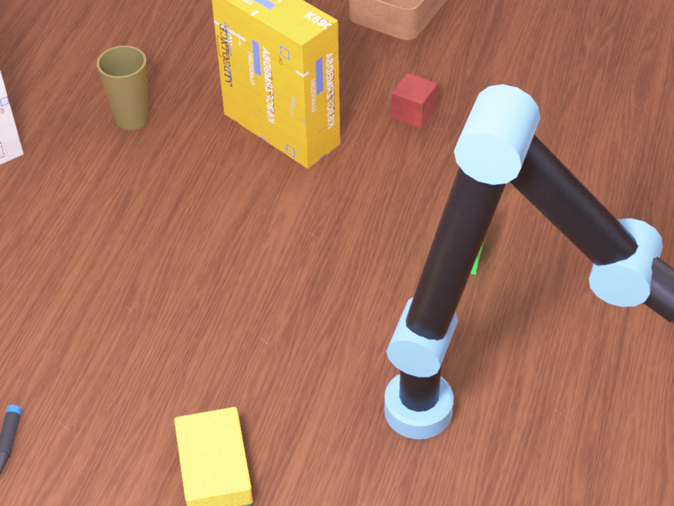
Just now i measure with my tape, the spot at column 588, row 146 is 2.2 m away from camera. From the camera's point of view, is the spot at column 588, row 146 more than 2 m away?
yep

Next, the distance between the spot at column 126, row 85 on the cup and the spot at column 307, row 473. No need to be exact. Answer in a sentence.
As the crow flies, the spot at column 126, row 85 on the cup to the spot at column 307, row 473 is 0.8 m.

